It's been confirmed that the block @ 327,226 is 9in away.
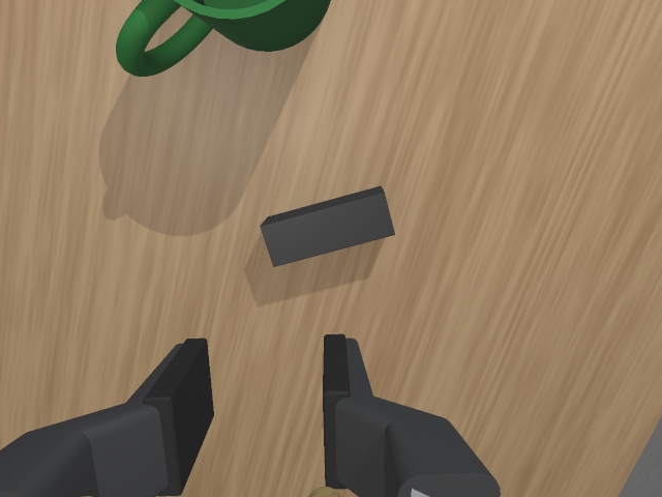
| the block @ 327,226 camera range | 9in |
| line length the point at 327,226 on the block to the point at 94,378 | 7in |
